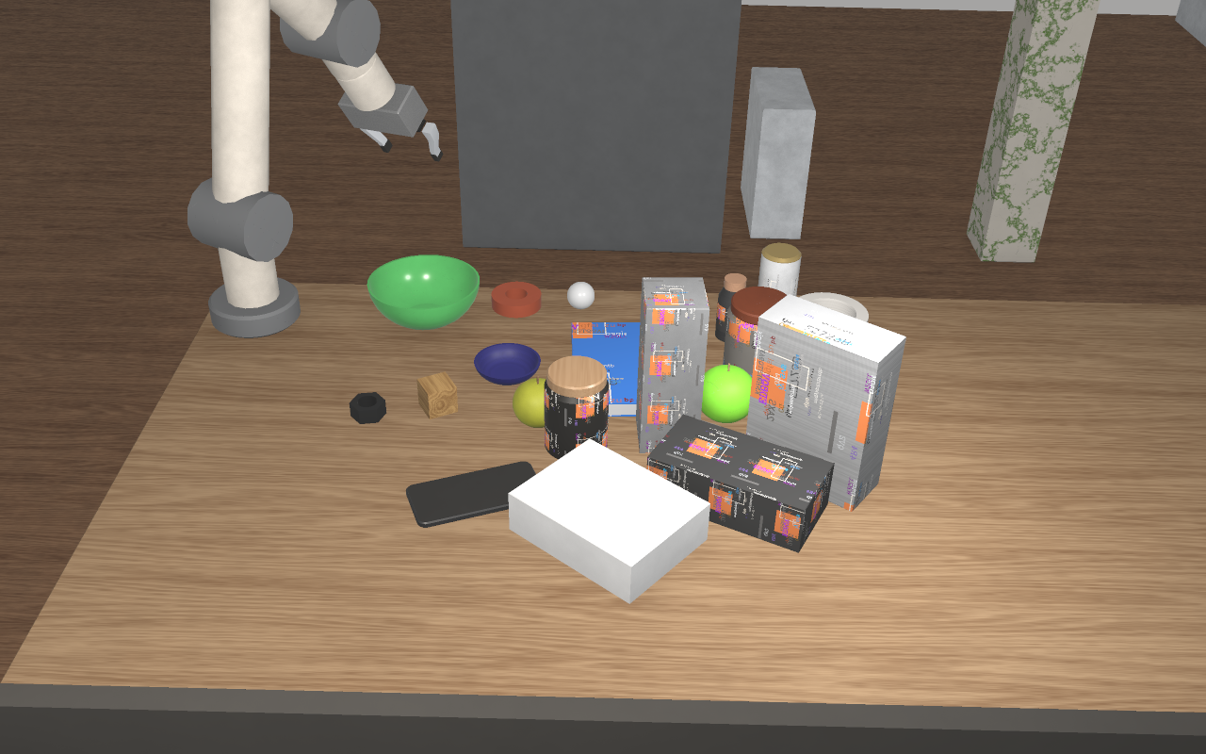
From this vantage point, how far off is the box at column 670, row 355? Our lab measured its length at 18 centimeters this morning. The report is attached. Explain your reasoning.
Real size ≈ 18.0 cm (from the question)
Edge pixels: (669, 430), (676, 277)
Size in the image = √((676 − 669)² + (430 − 277)²) = 153 px
Focal length ≈ 1190 px
Depth = focal length × real size ÷ size in the image = 1190 × 18.0 ÷ 153 = 140.0 cm
